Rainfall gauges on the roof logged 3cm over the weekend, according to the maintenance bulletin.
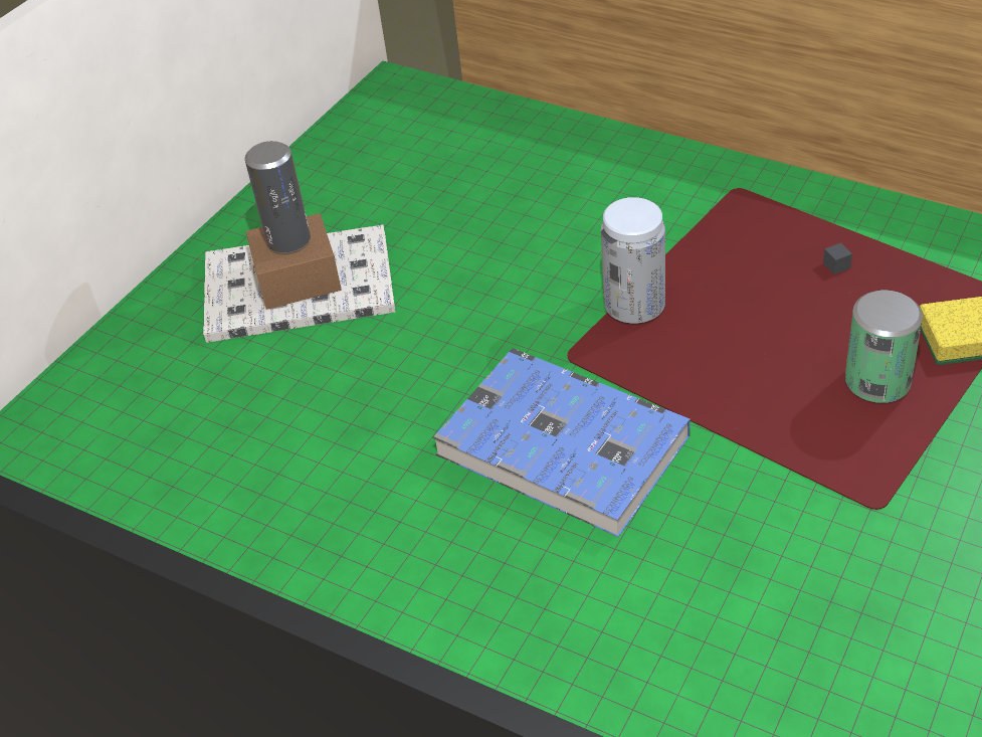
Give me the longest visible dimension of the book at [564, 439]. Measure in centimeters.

23cm

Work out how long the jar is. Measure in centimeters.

15cm

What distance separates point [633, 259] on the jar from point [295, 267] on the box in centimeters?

41cm

